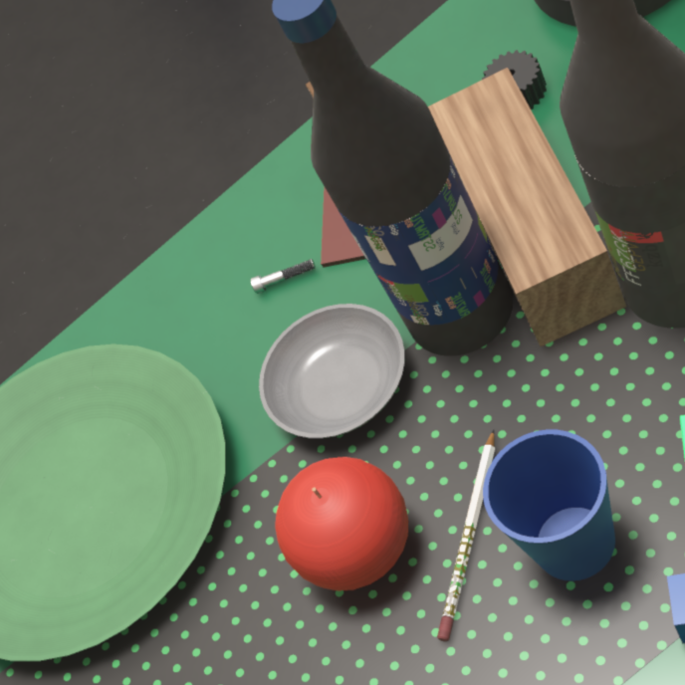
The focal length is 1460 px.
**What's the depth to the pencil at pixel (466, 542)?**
0.9 meters

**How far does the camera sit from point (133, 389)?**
1.054 meters

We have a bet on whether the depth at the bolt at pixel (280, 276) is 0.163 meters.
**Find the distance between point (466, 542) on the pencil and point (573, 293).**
0.174 meters

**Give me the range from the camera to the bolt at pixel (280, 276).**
1.067 meters

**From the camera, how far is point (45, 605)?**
0.987 meters

